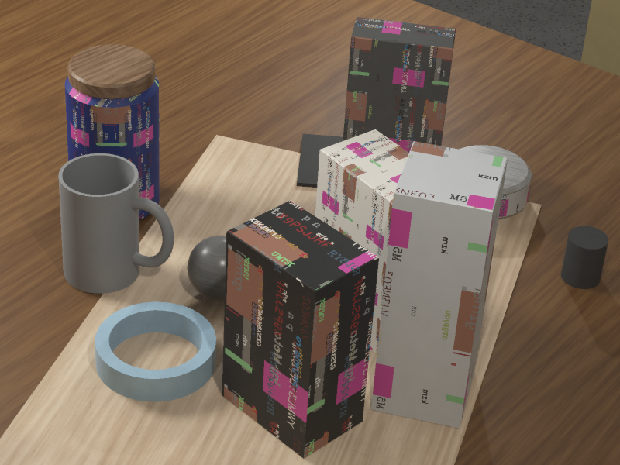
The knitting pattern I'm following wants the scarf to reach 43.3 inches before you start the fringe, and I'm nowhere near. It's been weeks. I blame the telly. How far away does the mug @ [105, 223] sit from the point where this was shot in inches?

49.6 inches

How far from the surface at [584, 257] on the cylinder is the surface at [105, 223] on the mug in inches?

16.6 inches

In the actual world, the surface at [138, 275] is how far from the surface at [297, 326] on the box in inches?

11 inches

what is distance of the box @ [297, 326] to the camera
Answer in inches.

42.7 inches

